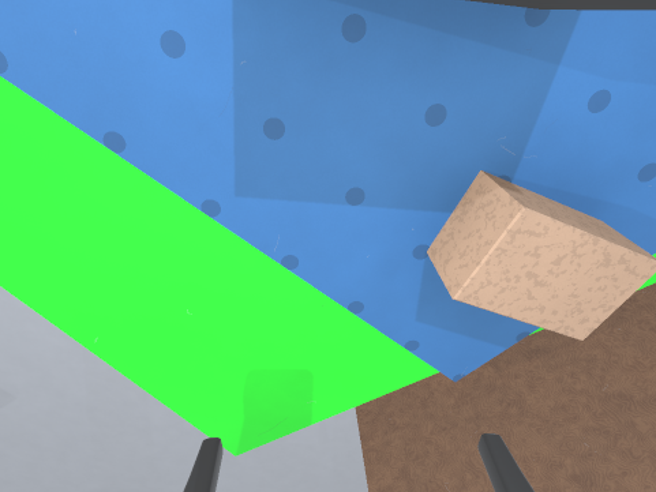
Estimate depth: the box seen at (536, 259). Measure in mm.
roughly 159 mm
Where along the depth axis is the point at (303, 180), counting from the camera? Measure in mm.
roughly 176 mm
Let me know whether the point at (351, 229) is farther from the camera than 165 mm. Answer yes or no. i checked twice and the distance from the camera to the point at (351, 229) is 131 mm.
no
